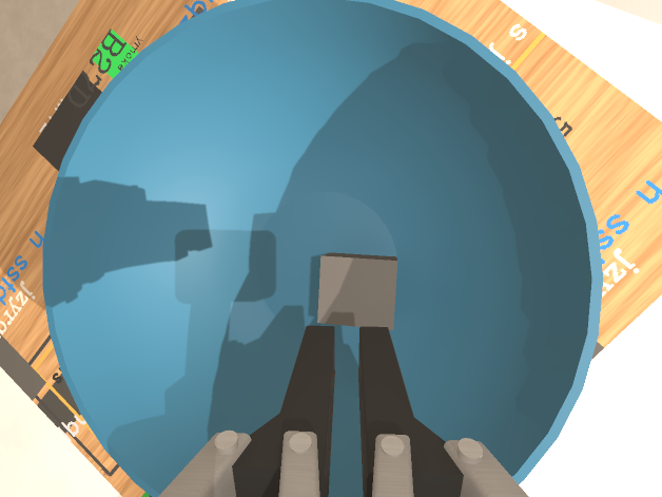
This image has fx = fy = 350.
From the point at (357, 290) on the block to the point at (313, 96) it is 3.5 inches.
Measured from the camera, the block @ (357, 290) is 6.2 inches away.
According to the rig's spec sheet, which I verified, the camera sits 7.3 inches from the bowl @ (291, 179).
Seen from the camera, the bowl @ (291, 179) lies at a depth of 7.3 inches.
